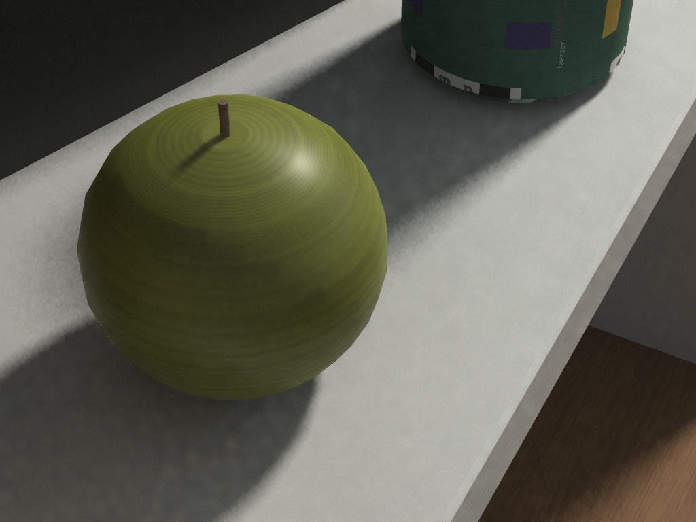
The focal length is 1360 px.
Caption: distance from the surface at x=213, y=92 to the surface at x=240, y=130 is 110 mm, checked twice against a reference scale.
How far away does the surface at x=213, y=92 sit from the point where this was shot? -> ~370 mm.
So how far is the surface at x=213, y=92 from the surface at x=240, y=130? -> 110 mm.
